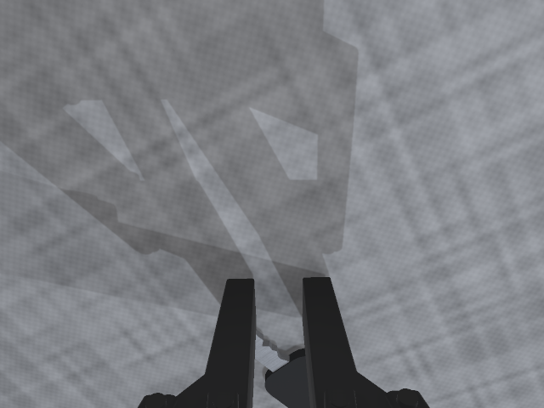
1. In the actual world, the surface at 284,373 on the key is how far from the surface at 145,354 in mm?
51
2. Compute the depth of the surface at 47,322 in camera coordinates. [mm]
158
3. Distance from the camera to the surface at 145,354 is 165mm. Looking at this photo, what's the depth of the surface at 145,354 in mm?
165
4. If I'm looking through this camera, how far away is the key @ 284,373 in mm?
163
